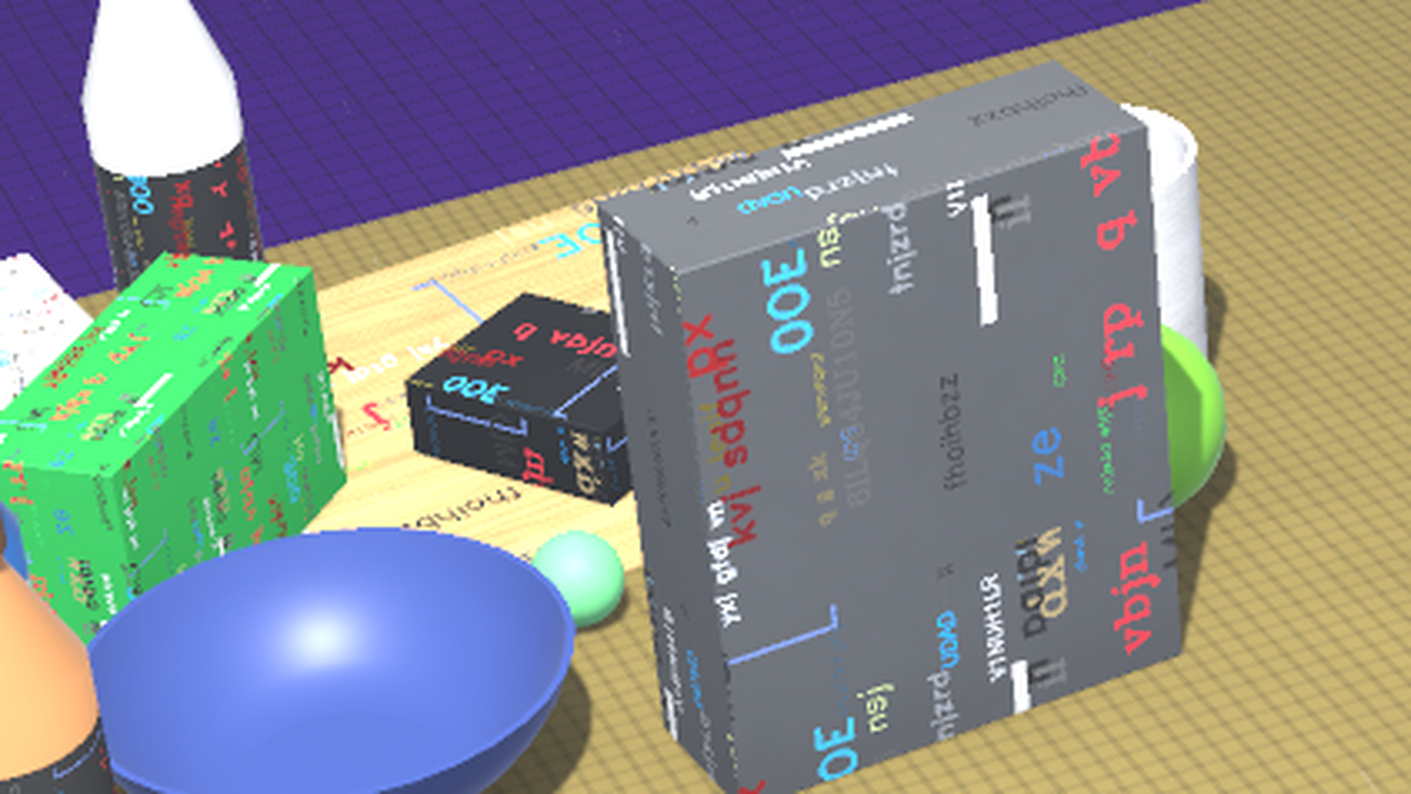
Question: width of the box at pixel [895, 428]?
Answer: approximately 0.18 metres

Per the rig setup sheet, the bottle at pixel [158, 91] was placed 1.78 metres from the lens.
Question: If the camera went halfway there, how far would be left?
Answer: 0.89 metres

